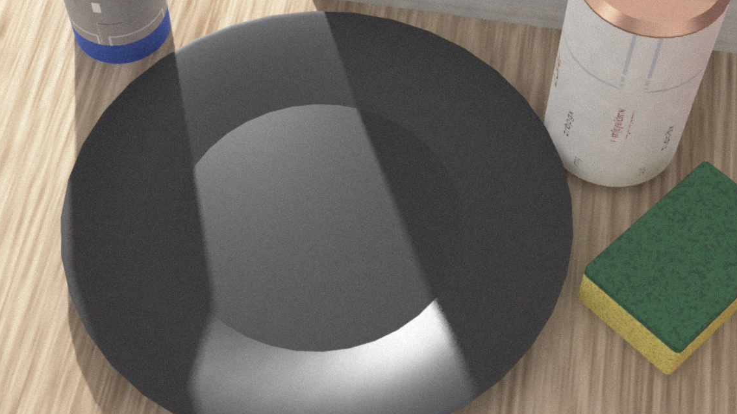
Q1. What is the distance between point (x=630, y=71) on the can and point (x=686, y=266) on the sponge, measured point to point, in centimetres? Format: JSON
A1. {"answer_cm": 9.2}

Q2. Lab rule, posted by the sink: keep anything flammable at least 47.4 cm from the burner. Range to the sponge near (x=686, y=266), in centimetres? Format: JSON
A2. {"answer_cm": 56.7}

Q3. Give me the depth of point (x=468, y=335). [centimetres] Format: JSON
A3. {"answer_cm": 56.9}

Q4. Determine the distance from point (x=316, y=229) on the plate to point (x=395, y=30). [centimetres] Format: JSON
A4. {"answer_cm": 11.8}

